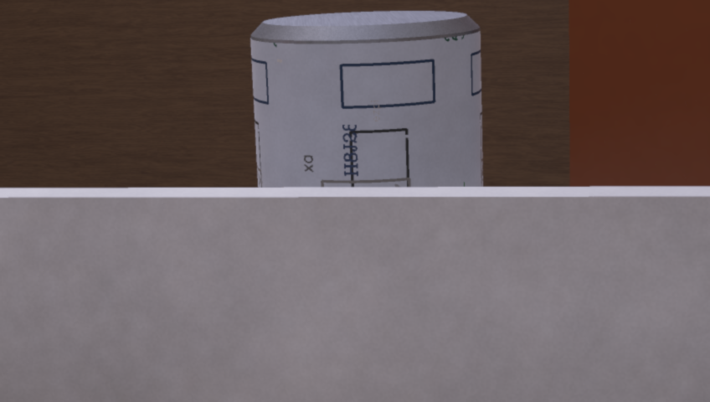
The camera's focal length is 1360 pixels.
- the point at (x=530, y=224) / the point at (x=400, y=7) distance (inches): 116.9
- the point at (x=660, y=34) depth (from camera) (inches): 58.1
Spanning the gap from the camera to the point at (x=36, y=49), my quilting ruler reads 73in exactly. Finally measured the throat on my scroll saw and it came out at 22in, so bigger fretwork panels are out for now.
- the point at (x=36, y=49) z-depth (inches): 73
